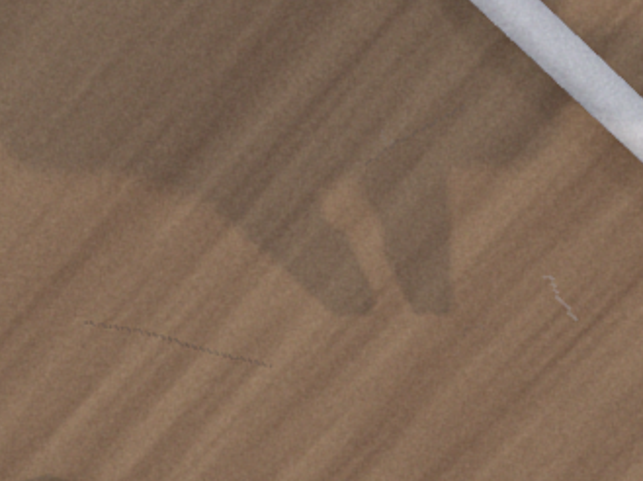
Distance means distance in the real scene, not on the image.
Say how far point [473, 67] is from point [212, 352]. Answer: 2.4 inches
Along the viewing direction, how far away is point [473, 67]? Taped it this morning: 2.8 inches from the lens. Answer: 2.8 inches
